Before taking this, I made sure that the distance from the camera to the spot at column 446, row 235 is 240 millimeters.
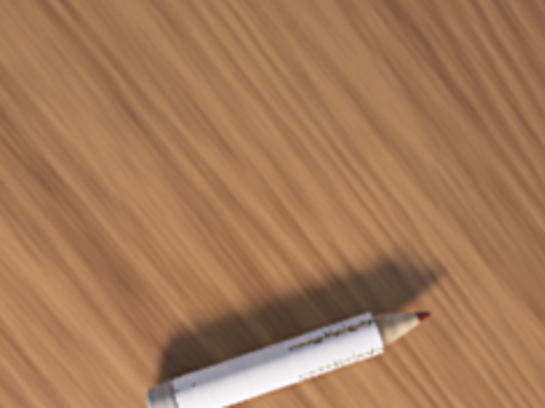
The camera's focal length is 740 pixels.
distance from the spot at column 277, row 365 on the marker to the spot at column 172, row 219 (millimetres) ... 57
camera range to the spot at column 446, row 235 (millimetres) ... 240
